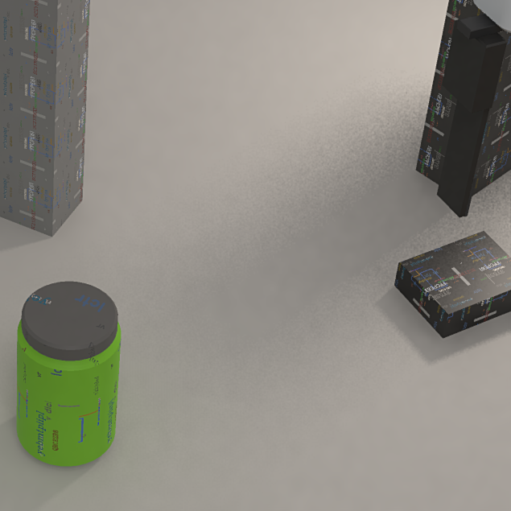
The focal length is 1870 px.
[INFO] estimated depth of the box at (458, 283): 1.51 m
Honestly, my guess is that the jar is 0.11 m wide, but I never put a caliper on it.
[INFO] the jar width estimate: 0.07 m
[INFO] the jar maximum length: 0.14 m
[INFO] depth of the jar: 1.31 m
